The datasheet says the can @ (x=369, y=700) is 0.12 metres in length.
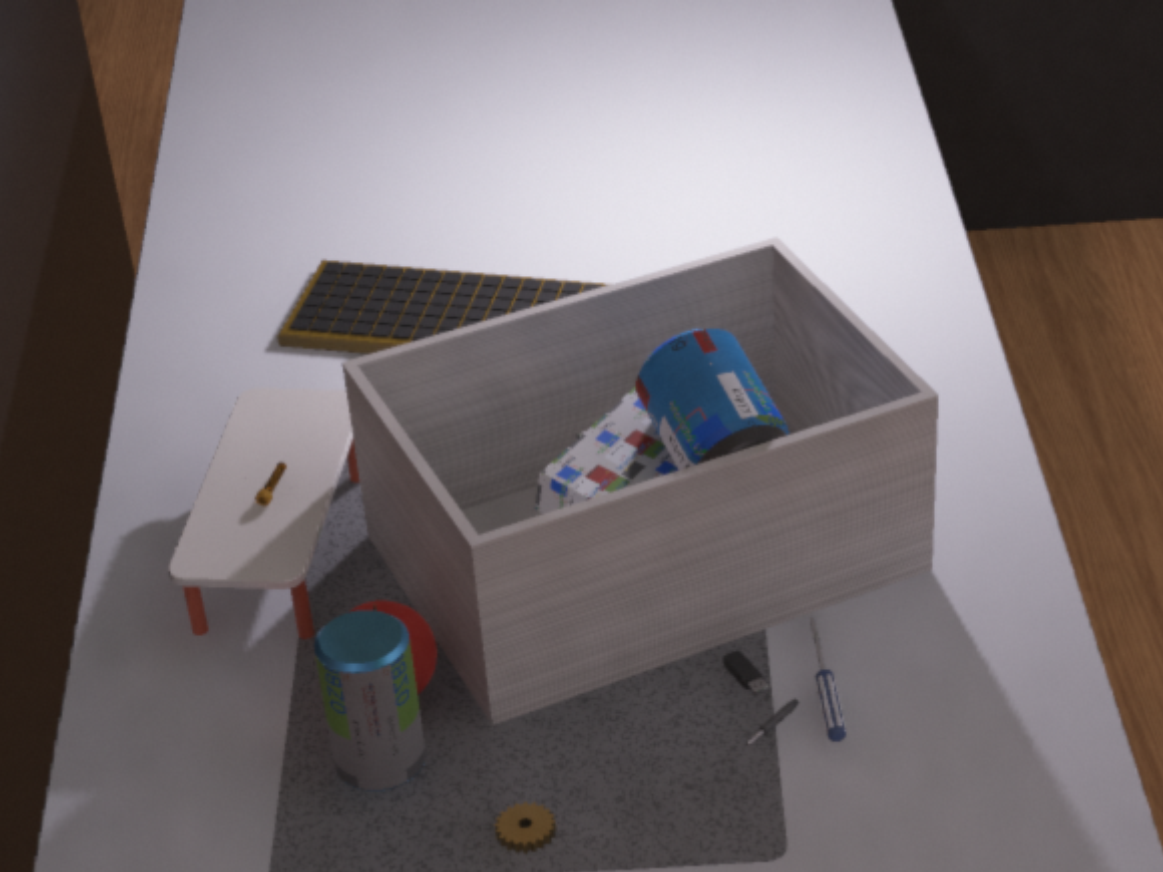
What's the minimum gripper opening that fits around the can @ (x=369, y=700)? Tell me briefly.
0.06 metres wide.
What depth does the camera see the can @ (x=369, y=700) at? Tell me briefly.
Depth: 1.56 metres.
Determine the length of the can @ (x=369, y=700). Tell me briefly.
It's 0.12 metres, as stated.
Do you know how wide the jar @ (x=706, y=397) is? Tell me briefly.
0.08 metres wide.
